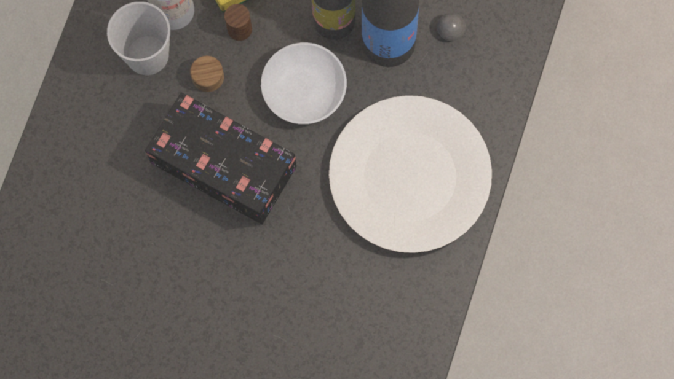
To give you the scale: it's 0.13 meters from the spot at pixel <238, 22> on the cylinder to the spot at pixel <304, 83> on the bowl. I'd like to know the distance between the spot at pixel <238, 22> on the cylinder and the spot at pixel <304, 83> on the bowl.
0.13 meters

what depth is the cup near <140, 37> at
2.47 meters

